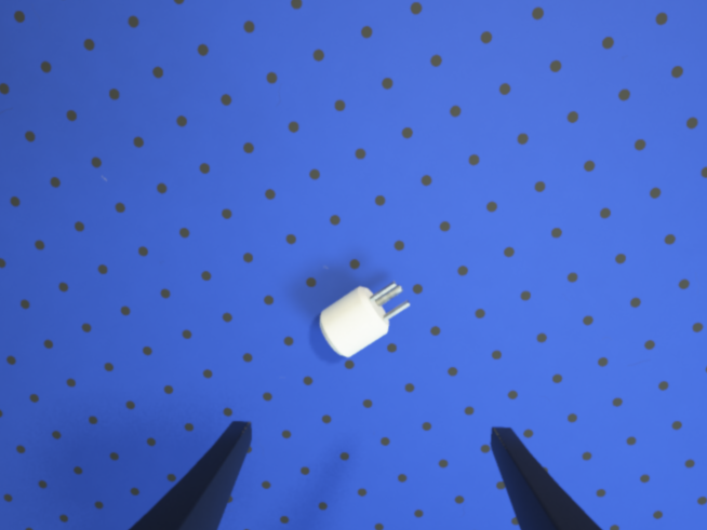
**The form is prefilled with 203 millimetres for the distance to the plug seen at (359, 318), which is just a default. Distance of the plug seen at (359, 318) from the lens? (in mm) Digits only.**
230

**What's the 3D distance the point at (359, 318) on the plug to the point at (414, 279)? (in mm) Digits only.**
46

